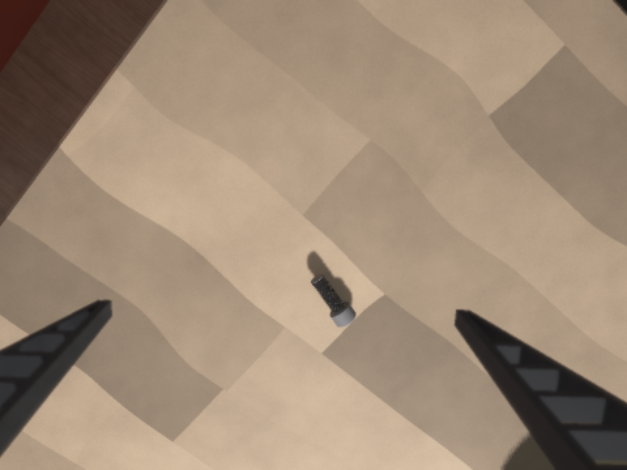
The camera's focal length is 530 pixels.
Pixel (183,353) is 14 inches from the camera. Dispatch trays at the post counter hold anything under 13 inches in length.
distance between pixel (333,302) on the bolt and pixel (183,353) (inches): 4.3
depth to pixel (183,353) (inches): 14
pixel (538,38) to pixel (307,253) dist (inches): 7.4
